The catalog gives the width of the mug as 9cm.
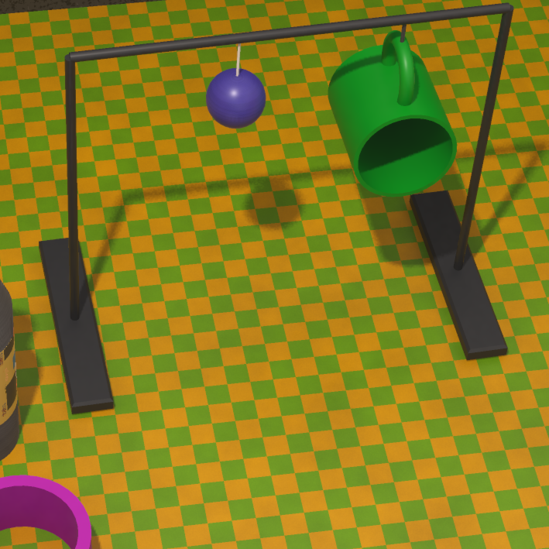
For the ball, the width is 5cm.
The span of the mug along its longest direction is 13cm.
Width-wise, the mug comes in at 9cm.
